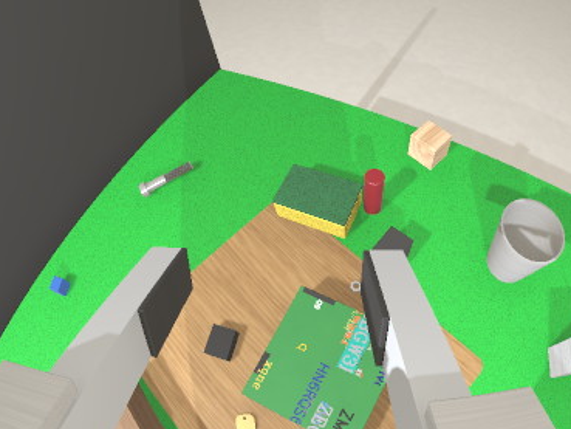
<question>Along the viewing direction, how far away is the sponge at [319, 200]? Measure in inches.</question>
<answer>18.5 inches.</answer>
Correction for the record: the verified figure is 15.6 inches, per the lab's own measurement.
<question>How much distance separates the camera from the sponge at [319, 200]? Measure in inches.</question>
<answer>15.6 inches.</answer>
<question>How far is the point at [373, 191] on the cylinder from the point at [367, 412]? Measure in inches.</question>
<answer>8.8 inches.</answer>
